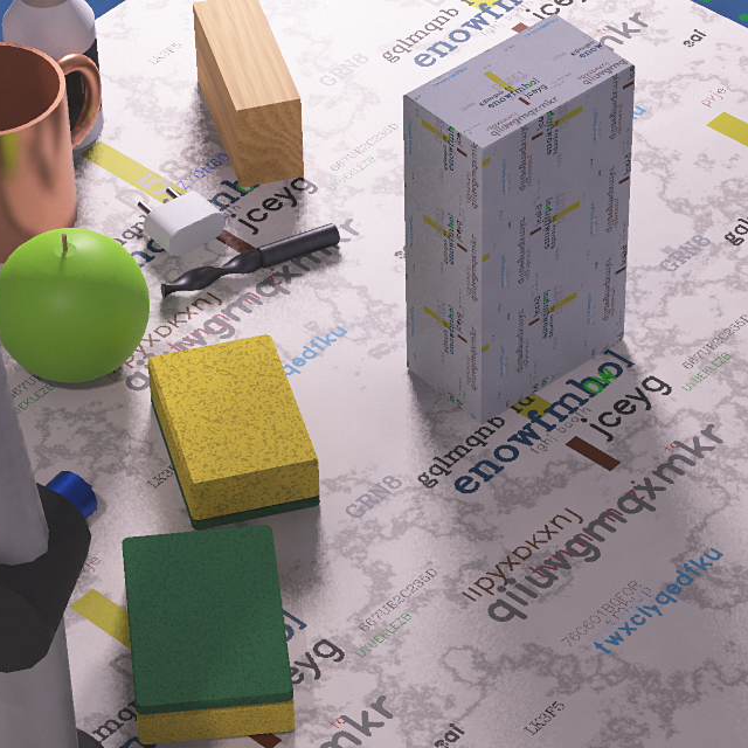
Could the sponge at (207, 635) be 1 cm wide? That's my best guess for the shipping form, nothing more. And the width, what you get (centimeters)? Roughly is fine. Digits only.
7
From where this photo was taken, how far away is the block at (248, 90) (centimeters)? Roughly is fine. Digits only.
190
